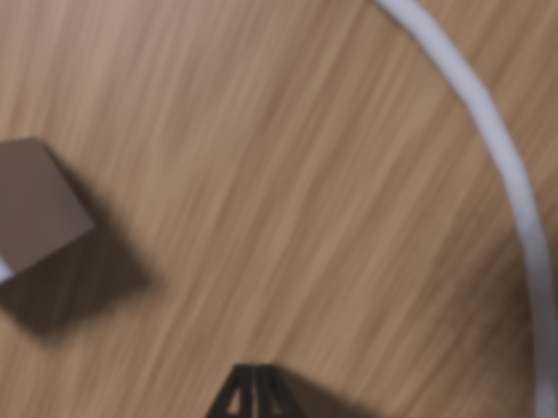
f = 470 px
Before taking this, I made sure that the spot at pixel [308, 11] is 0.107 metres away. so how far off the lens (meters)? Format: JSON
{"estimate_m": 0.107}
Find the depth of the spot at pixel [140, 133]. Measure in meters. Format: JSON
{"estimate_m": 0.116}
